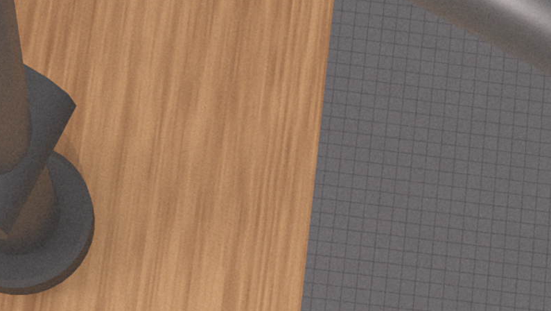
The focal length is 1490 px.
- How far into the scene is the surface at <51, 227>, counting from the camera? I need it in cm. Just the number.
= 91.2
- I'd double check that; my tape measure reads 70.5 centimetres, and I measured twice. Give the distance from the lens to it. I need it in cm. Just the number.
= 70.5
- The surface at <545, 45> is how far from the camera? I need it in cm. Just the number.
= 28.1
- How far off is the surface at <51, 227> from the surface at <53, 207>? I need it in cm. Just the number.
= 1.6
